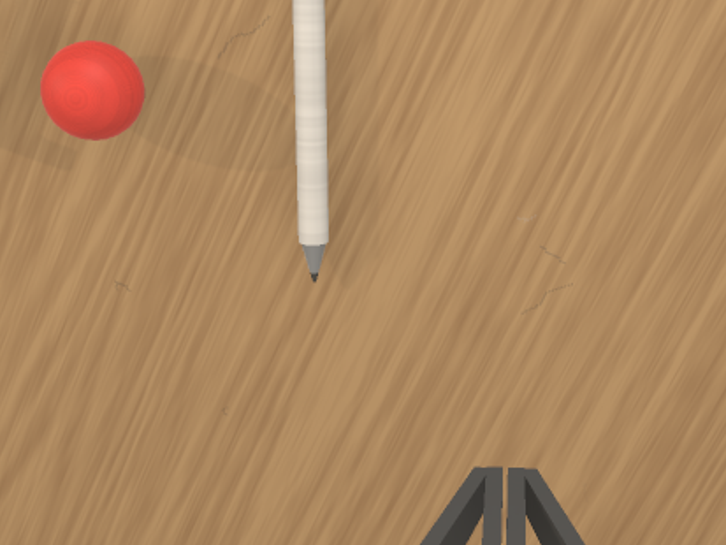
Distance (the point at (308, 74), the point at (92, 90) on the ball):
6.2 centimetres
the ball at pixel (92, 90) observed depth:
35.8 centimetres
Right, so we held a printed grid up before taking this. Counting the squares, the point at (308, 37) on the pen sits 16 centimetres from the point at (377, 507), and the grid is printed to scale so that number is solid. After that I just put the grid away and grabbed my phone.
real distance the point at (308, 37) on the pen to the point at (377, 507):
16 centimetres
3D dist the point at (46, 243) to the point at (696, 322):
21 centimetres
